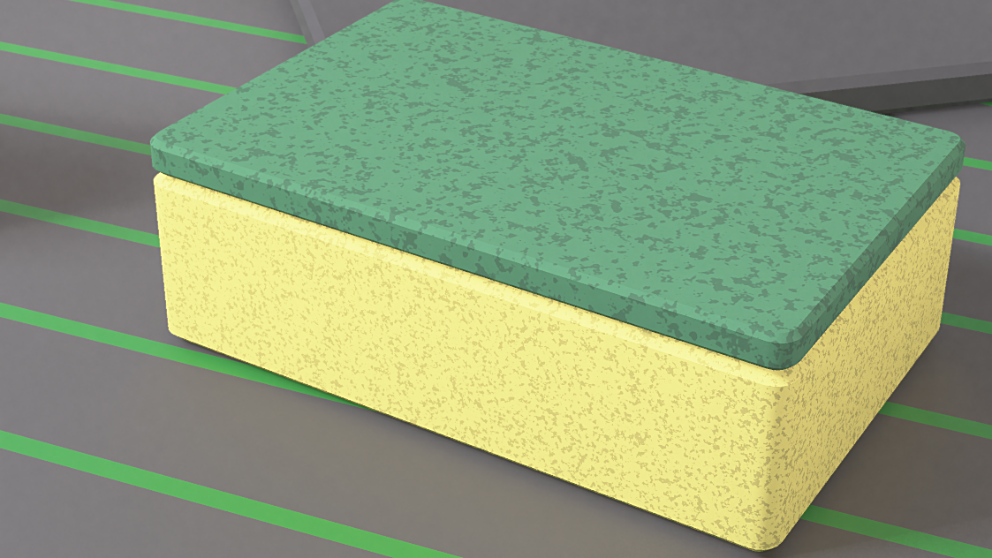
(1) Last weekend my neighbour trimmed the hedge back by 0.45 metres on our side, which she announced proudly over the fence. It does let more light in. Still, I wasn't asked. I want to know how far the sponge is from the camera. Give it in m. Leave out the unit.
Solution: 0.257
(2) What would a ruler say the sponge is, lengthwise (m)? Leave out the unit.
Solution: 0.128
